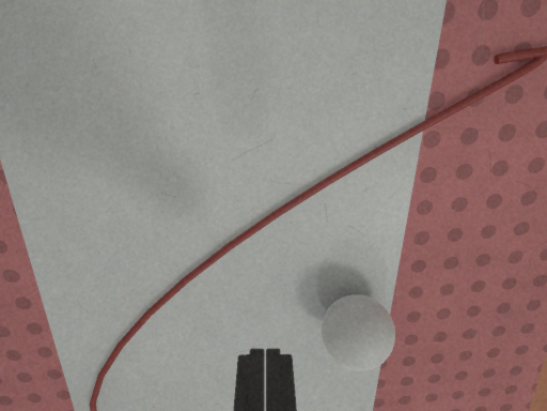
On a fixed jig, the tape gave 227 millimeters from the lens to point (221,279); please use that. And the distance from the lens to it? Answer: 227 millimeters
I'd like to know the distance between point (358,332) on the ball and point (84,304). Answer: 152 millimeters
